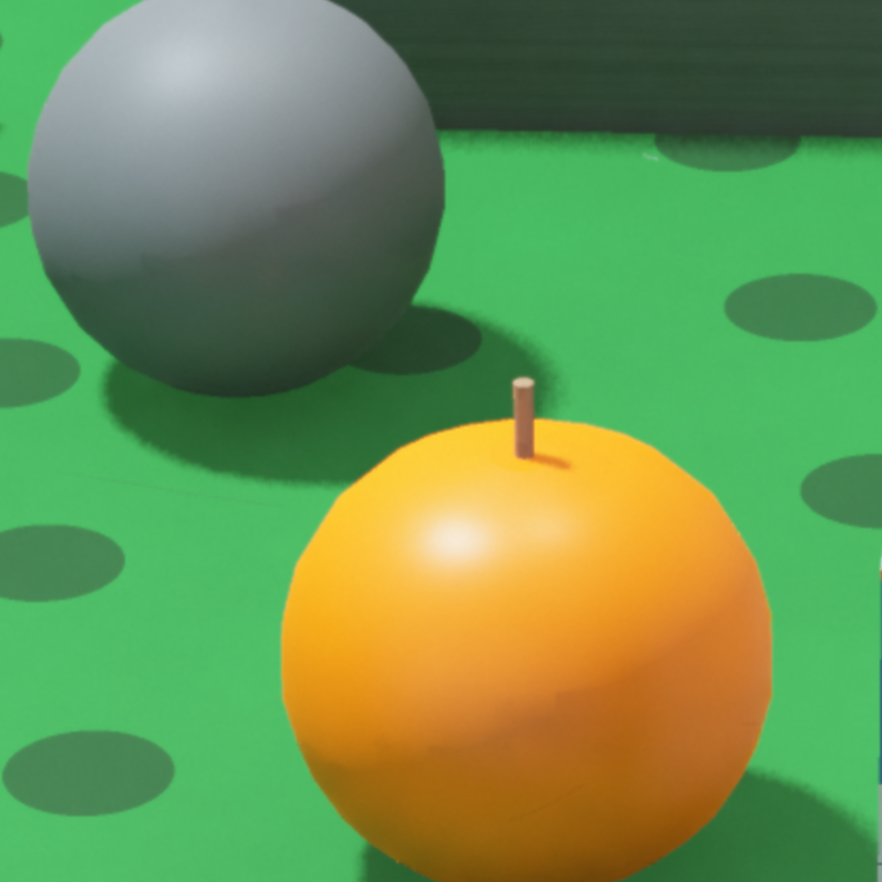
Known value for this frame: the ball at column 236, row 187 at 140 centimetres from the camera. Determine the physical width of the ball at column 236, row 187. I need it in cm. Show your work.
Distance = 140.0 cm, as given
Endpoints: (52, 96), (422, 281)
Apparent span = √((422 − 52)² + (281 − 96)²) = 414 px
Focal length ≈ 7410 px
Actual span = distance × apparent span / focal length = 140.0 × 414 / 7410 = 7.8 cm
